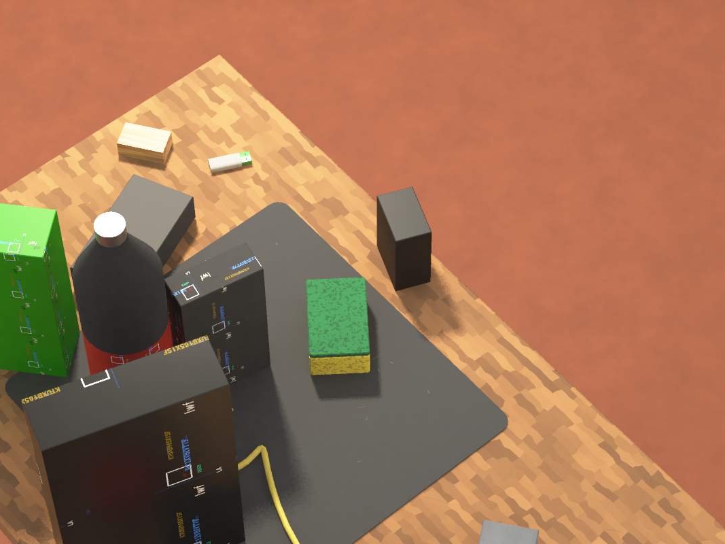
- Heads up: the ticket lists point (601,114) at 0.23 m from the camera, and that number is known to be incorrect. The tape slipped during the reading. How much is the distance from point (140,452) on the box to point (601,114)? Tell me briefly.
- Roughly 1.53 m in a straight line.
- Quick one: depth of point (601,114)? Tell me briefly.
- Close to 3.48 m.
